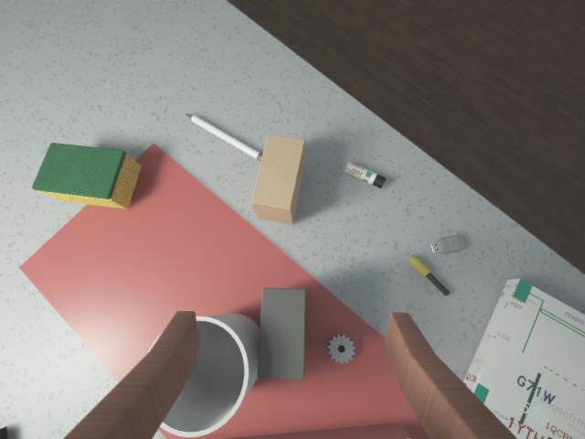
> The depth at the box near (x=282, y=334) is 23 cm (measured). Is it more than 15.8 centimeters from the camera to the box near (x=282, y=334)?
Yes.
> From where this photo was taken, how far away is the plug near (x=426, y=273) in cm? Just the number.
31.8
